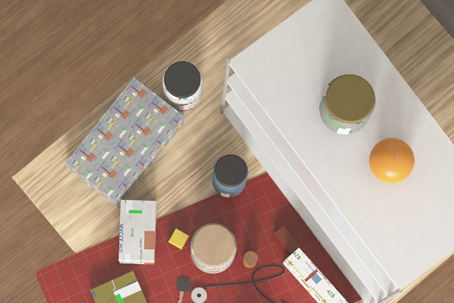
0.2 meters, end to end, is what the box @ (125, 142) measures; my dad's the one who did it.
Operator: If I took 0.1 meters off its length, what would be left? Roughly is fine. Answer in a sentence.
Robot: That would be 0.1 meters.
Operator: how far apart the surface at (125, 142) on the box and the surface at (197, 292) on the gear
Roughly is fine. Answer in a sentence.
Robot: I get 0.3 meters.
